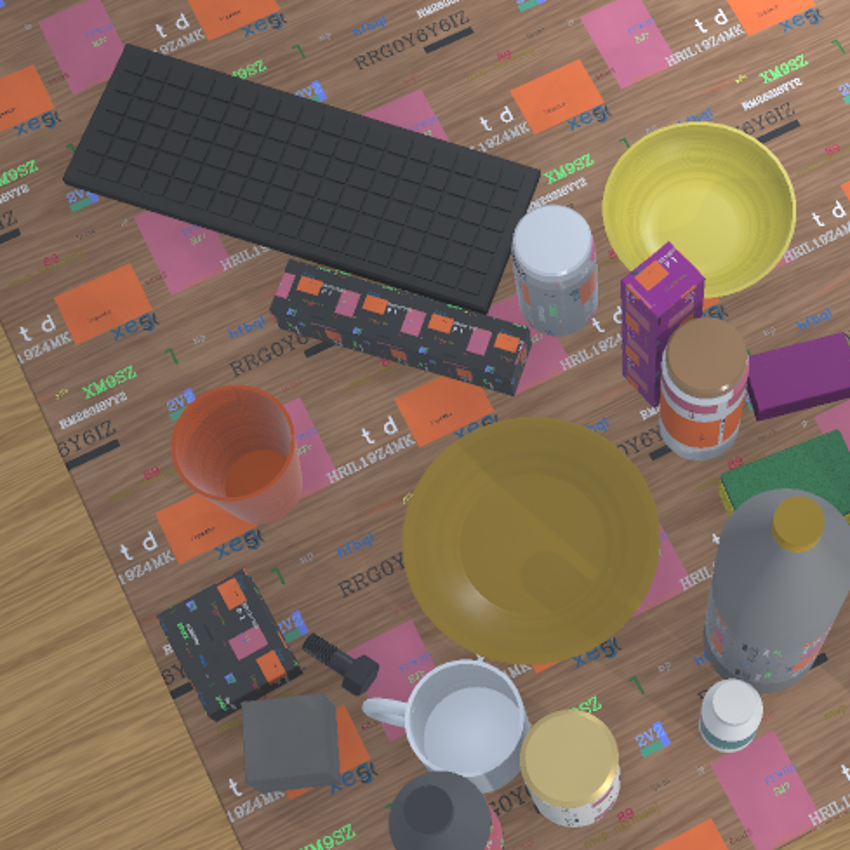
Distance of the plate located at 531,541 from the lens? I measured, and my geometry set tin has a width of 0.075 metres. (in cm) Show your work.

True span ≈ 19.3 cm
Endpoints: (402, 540), (659, 540)
Span in the image = 659 - 402 = 257 px
Focal length ≈ 1730 px
Depth = focal length · true span / span in the image = 1730 · 19.3 / 257 = 129.9 cm
